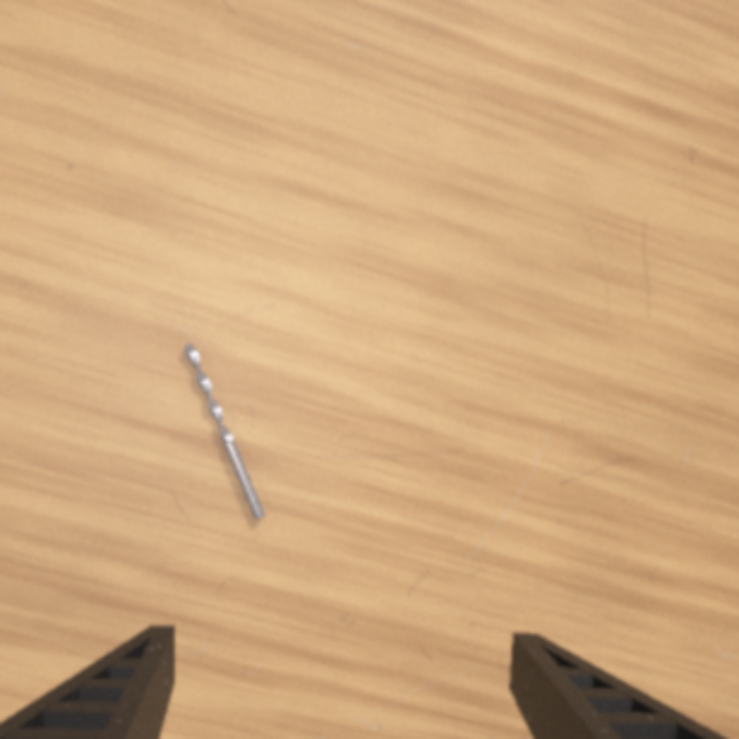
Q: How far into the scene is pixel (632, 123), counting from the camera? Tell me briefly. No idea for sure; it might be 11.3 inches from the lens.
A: 11.5 inches.
